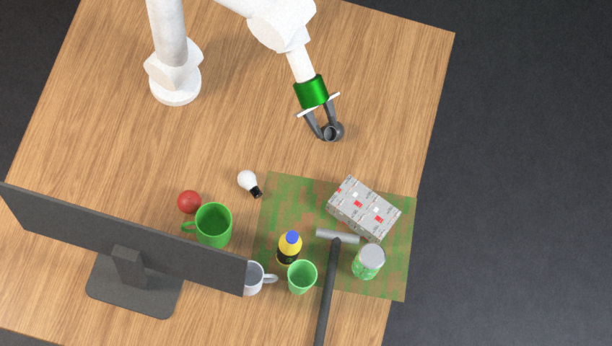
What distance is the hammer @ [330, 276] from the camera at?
Looks like 2.2 m.
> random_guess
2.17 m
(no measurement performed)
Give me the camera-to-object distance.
The camera is 2.2 m from the hammer @ [330, 276].
